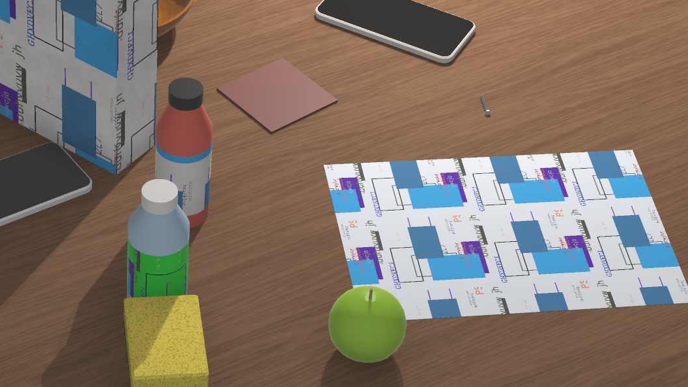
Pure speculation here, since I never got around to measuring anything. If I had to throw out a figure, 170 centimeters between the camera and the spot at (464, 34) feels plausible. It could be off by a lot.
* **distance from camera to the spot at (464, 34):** 221 centimeters
